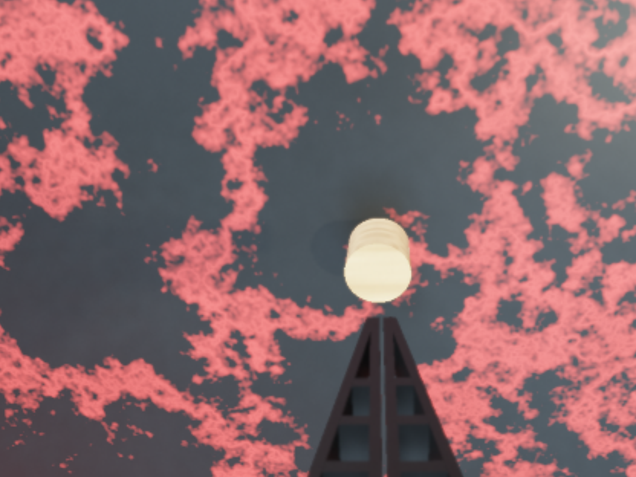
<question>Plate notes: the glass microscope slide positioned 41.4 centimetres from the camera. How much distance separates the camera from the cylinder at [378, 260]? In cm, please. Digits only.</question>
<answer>19.5</answer>
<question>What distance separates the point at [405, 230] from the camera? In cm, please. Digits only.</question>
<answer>21.3</answer>
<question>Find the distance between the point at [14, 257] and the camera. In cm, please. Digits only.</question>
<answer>24.1</answer>
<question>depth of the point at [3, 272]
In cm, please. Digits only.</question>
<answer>24.5</answer>
